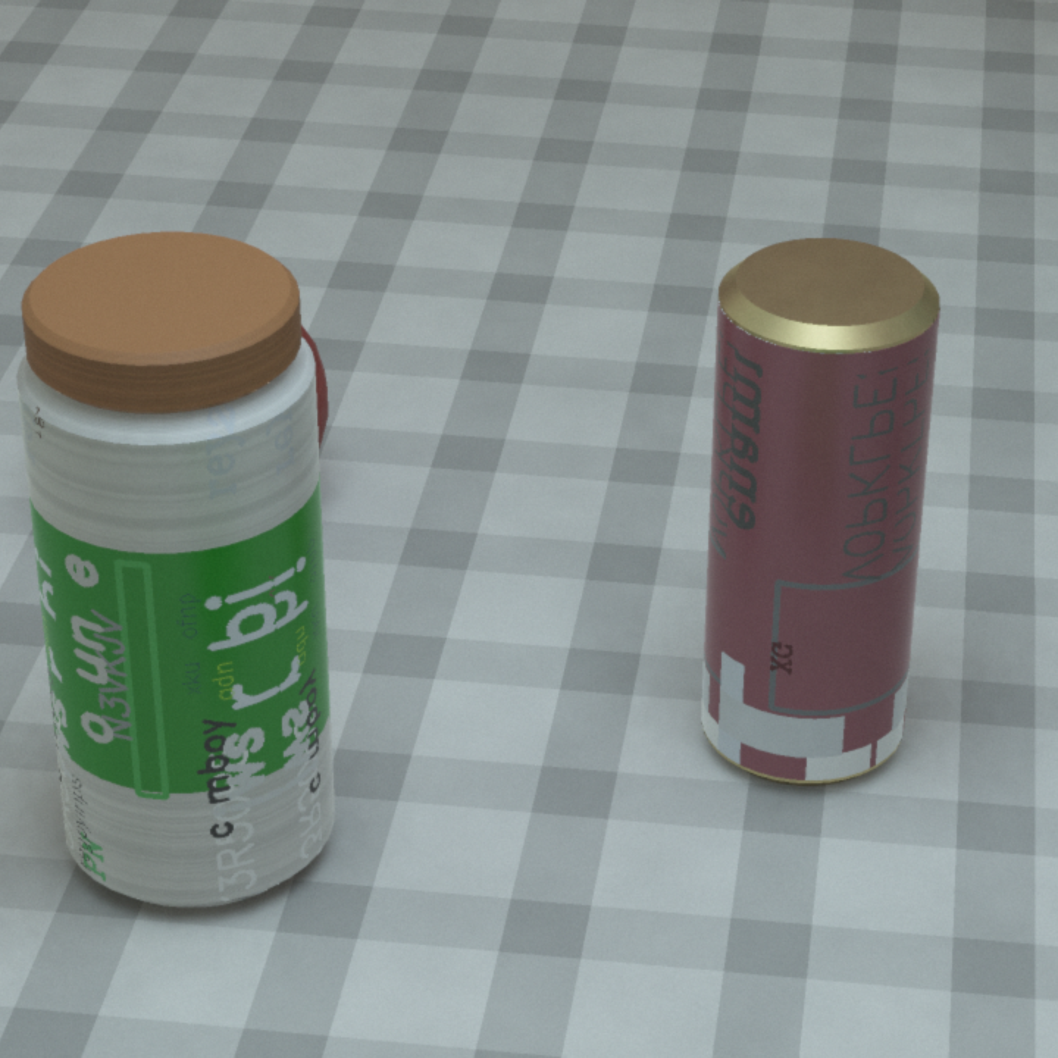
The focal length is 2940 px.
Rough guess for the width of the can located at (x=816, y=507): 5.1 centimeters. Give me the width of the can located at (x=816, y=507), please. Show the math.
Distance ≈ 72.1 cm
Edges: (710, 507), (922, 516)
Size in pixels = √((922 − 710)² + (516 − 507)²) = 212 px
True size = distance × size in pixels / focal length = 72.1 × 212 / 2940 = 5.2 cm
